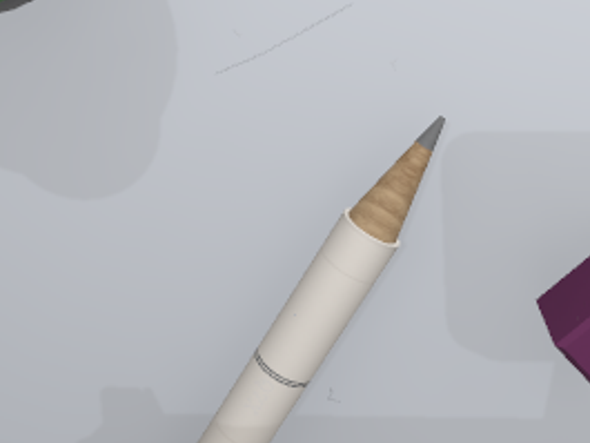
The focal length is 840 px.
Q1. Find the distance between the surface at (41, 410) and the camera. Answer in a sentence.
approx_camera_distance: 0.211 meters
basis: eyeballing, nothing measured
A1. Along the camera's viewing axis, the surface at (41, 410) is 0.203 meters out.

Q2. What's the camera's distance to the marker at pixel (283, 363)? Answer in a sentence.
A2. In camera coordinates, the marker at pixel (283, 363) has a depth of 0.177 meters.

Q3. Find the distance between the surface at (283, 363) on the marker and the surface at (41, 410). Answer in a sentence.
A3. The distance from the surface at (283, 363) on the marker to the surface at (41, 410) is 0.062 meters.

